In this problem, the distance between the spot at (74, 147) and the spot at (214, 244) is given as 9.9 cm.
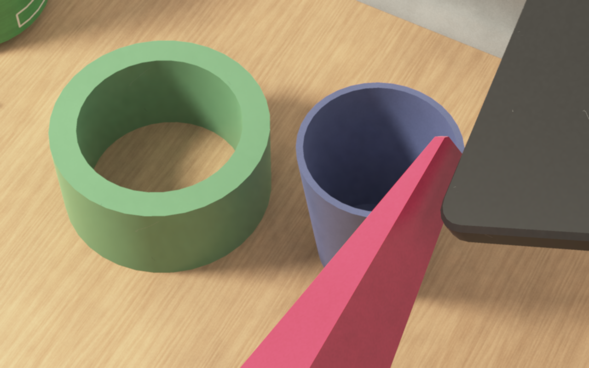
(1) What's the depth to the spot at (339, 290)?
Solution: 44.8 cm.
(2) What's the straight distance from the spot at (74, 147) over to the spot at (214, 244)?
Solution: 9.9 cm.
